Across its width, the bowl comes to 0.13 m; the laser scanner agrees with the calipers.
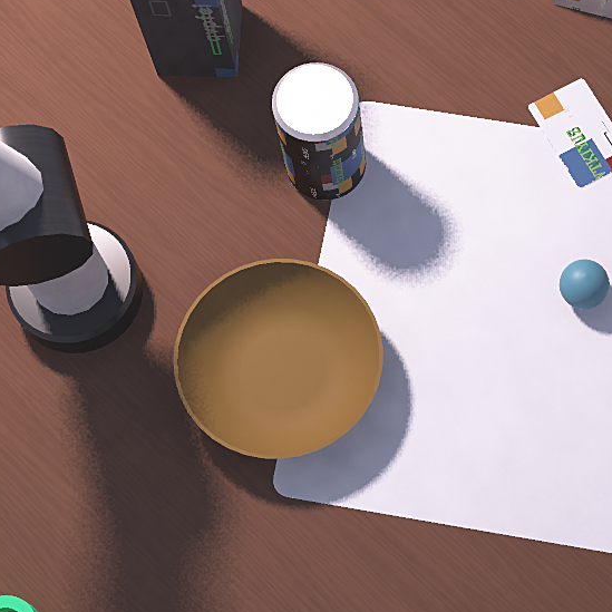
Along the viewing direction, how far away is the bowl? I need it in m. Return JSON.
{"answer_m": 1.03}
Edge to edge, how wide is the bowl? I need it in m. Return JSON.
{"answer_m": 0.13}
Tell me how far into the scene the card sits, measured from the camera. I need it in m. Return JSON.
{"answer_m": 1.07}
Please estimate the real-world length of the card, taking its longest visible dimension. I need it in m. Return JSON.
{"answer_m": 0.07}
